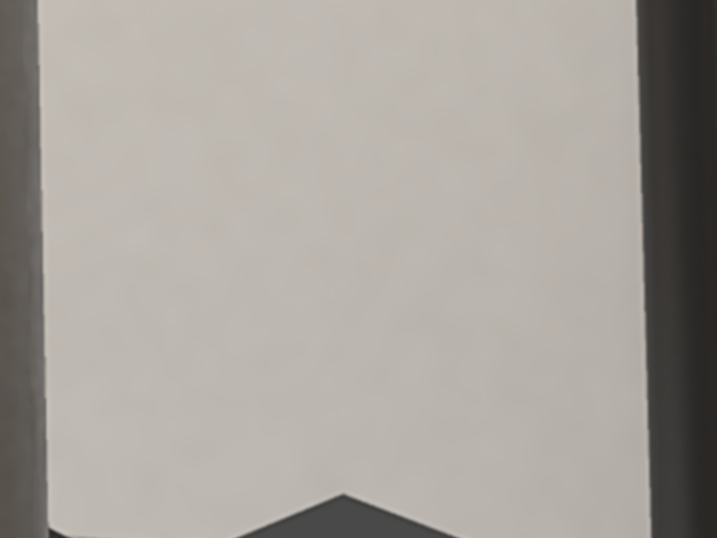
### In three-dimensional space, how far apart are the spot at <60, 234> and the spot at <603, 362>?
0.19 metres

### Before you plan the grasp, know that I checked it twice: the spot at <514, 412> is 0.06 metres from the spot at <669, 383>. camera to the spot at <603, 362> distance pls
1.57 metres

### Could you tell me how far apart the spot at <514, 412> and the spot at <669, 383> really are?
0.06 metres

